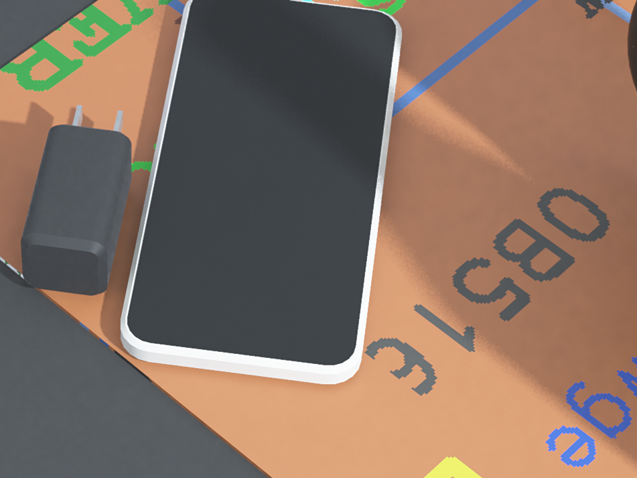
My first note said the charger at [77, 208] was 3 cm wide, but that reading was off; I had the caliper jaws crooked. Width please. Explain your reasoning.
Distance from the camera: about 72.1 cm
Edge pixels: (34, 189), (124, 209)
Size in the image = sqrt((124 - 34)^2 + (209 - 189)^2) = 92 px
Focal length: about 2440 px
Real size = distance from the camera * size in the image / focal length = 72.1 * 92 / 2440 = 2.7 cm
